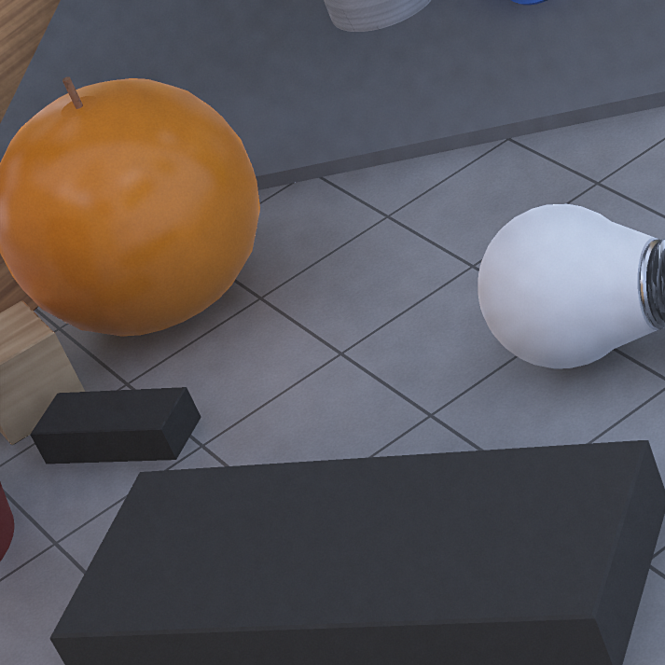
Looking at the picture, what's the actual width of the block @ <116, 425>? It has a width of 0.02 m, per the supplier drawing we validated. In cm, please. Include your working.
Actual size ~ 2.0 cm (given)
There's nothing to calculate: the width is 2.0 cm.
